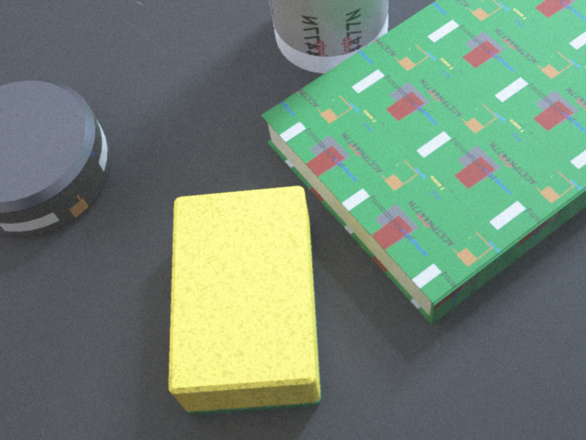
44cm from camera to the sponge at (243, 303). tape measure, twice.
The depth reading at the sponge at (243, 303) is 44cm.
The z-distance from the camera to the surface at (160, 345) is 48.5cm.
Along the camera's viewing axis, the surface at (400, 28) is 54.2cm out.
